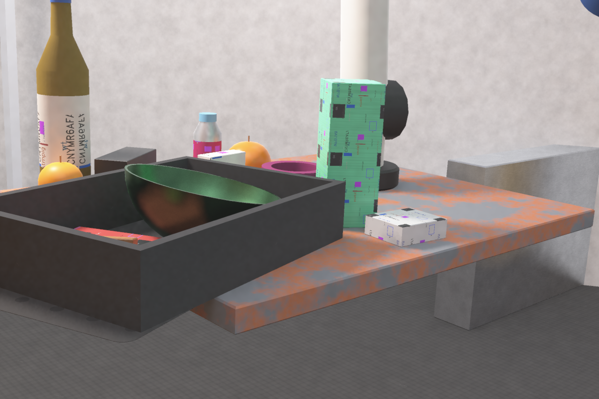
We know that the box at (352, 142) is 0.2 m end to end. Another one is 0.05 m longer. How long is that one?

Going by the figure you gave, it's 0.25 m.

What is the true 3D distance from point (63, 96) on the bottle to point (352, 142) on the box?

Straight line: 0.44 m.

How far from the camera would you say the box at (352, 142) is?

The camera is 1 m from the box at (352, 142).

